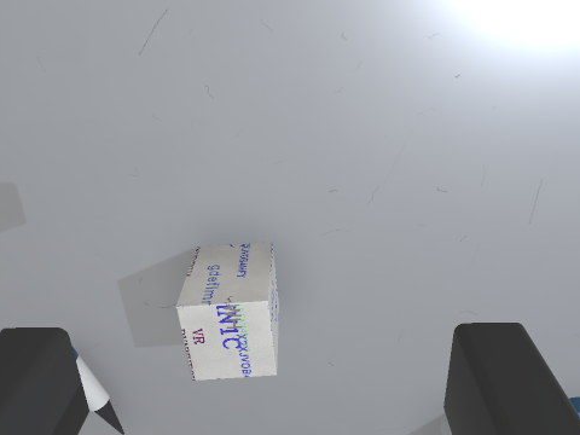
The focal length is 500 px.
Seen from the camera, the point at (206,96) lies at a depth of 330 mm.
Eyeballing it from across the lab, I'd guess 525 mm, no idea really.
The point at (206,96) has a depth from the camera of 330 mm.
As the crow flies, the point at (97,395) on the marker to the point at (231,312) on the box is 193 mm.
